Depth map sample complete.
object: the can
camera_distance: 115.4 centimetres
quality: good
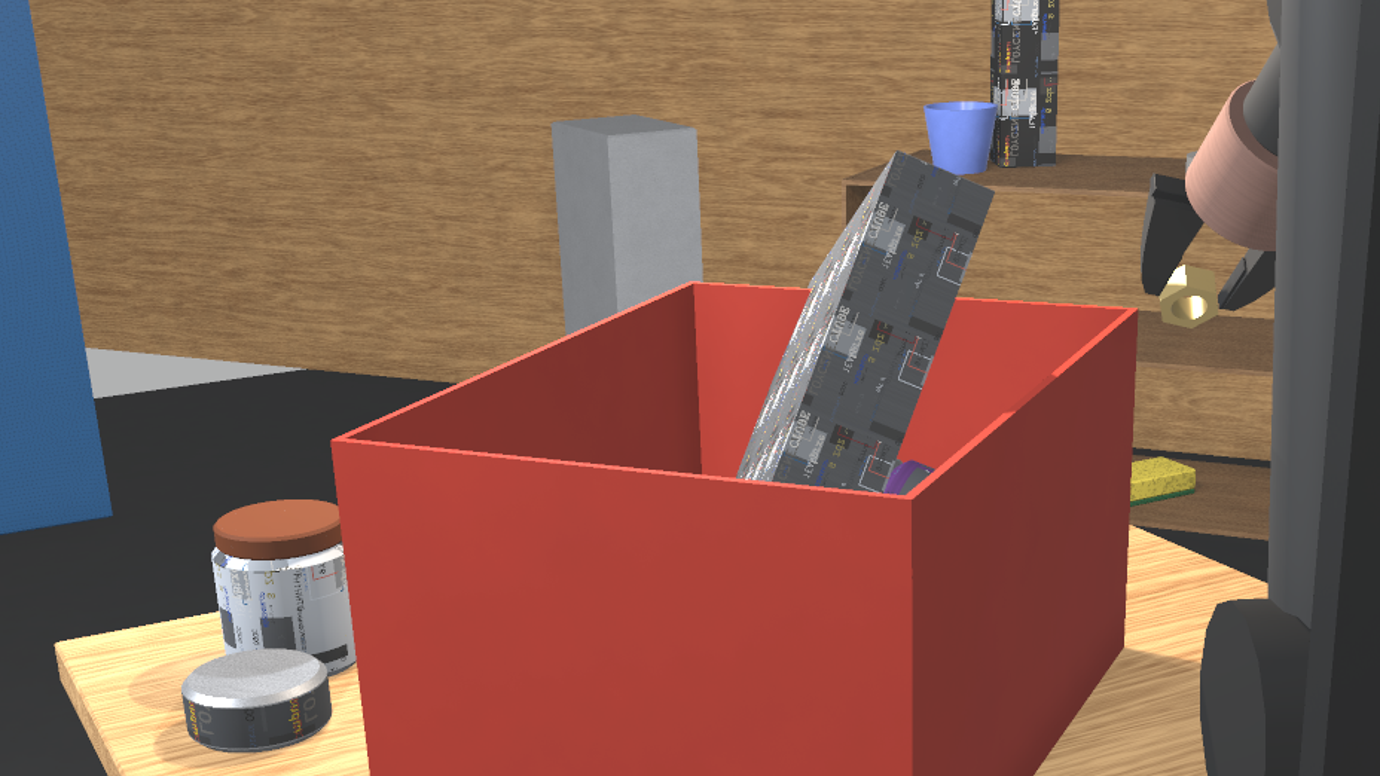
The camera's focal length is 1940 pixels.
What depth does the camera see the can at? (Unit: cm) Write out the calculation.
Distance ≈ 115.4 cm (from the question)
No estimate is needed, so the answer is 115.4 cm.
